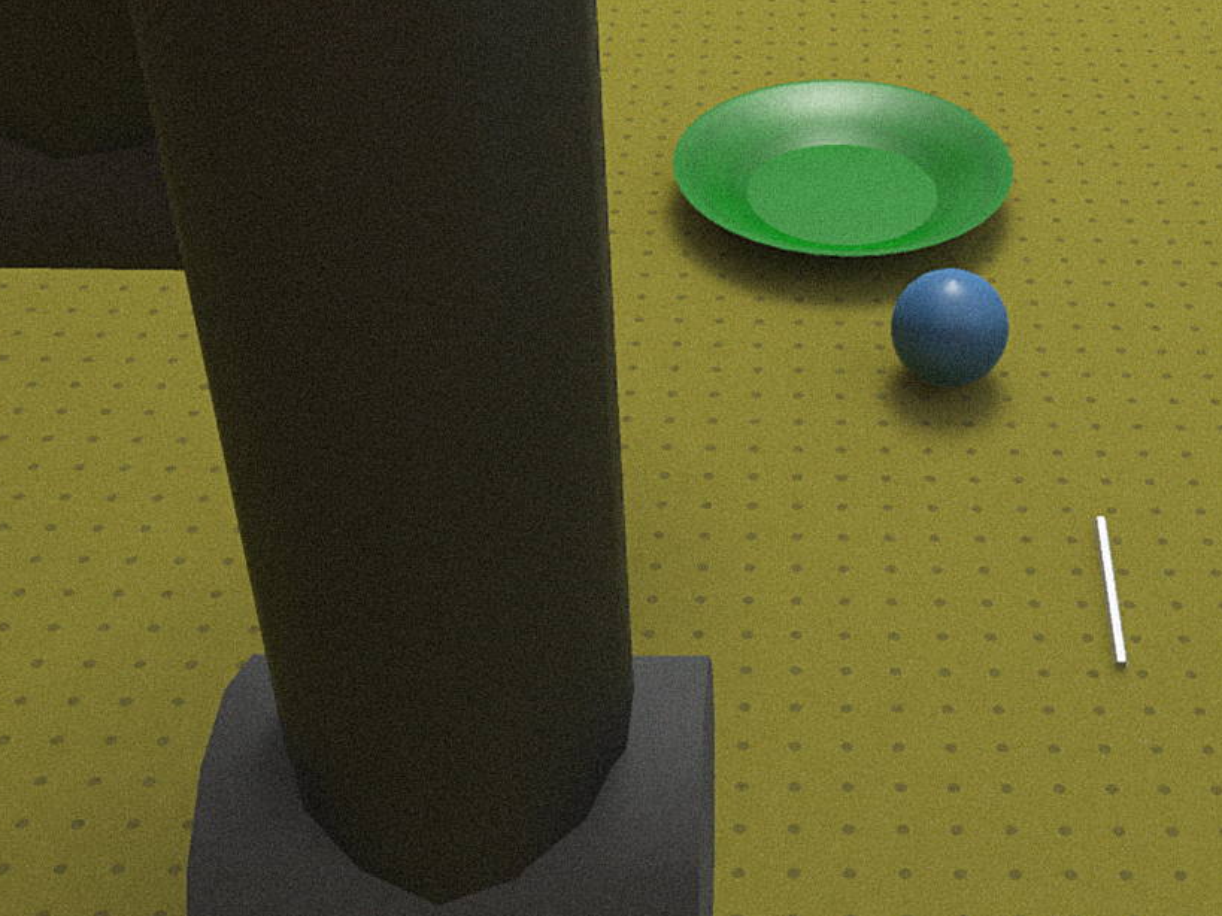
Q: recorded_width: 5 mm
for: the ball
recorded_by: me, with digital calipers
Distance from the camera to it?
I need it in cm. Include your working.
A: 5 mm can't be right, so I'll go by the picture.
Physical size ≈ 5.0 cm
Edges: (908, 369), (990, 287)
Size in pixels = √((990 - 908)² + (369 - 287)²) = 116 px
Focal length ≈ 1840 px
Distance from the camera = focal length × physical size / size in pixels = 1840 × 5.0 / 116 = 79.3 cm
